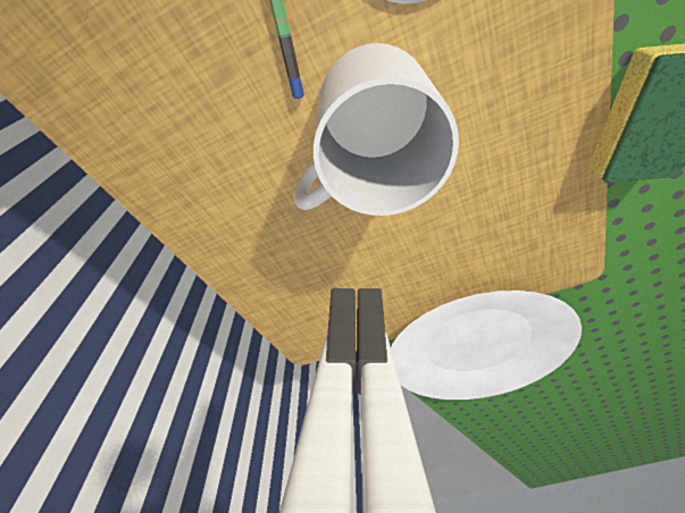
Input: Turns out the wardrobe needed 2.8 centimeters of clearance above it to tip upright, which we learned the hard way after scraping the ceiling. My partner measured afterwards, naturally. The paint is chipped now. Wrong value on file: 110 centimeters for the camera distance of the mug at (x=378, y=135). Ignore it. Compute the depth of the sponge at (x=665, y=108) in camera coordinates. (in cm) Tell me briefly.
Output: 23.2 centimeters.
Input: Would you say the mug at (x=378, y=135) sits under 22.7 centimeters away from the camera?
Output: no
